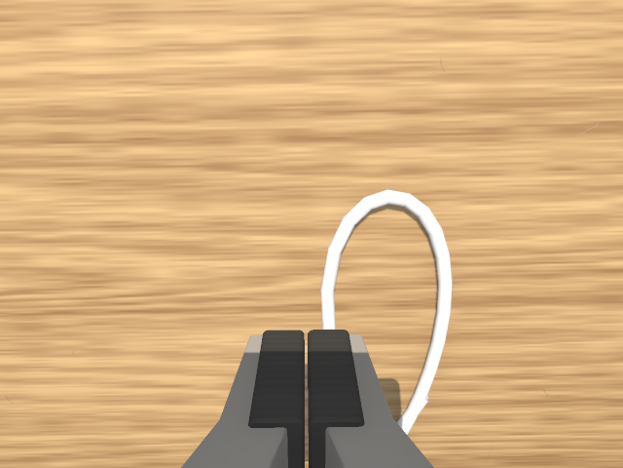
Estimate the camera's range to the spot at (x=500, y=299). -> 16.5 cm
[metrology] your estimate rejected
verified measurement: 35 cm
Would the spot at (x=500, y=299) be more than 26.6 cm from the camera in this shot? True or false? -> True
